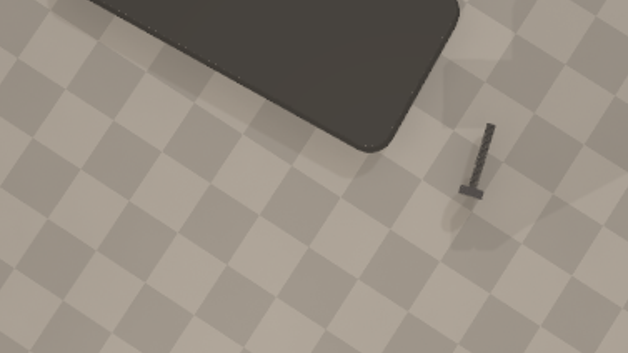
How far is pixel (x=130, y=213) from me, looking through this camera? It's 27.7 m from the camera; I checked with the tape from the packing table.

That 27.7 m doesn't fit this picture. I'd estimate 27.7 cm.

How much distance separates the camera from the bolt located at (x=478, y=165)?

about 25.4 cm

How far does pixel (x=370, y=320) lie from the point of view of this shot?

about 26.2 cm

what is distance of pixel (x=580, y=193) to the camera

about 25.4 cm

